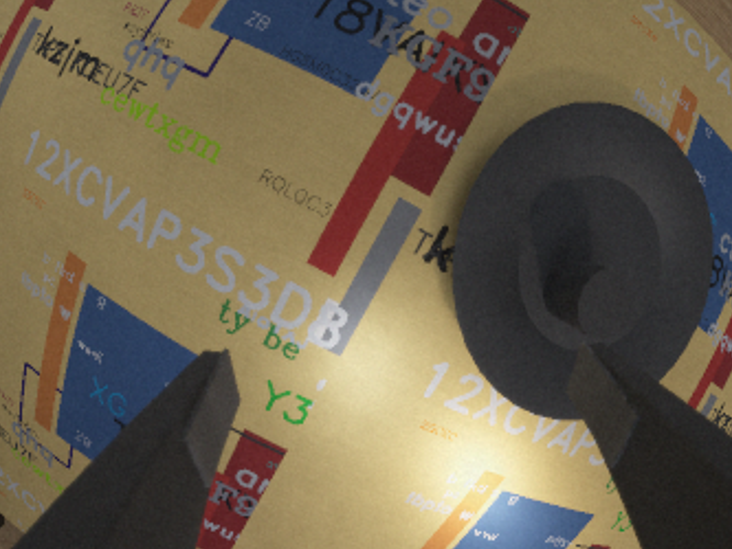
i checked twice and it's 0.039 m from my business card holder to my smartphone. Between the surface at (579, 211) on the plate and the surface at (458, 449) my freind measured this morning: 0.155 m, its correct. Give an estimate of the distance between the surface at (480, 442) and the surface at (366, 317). I get 0.106 m.
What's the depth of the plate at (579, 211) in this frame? That's 0.197 m.
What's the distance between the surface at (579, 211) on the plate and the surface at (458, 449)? No need to estimate: it's 0.155 m.
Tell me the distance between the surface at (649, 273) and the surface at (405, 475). It comes to 0.195 m.
